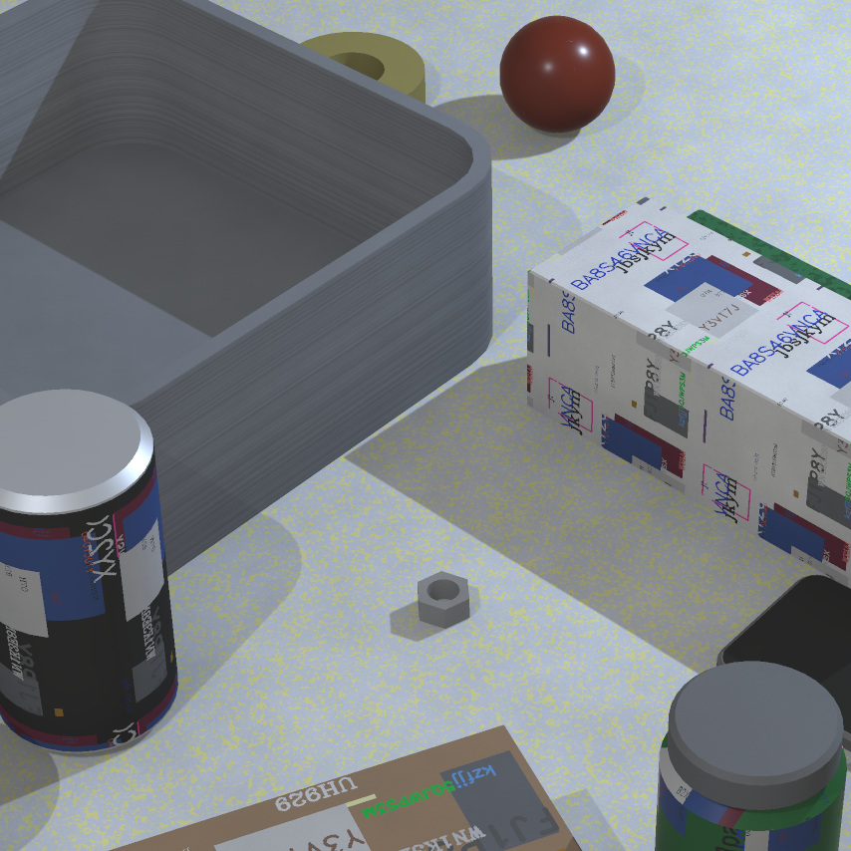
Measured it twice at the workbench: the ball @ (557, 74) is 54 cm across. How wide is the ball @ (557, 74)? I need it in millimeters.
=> 54 cm can't be right. It looks like about 54 millimetres.
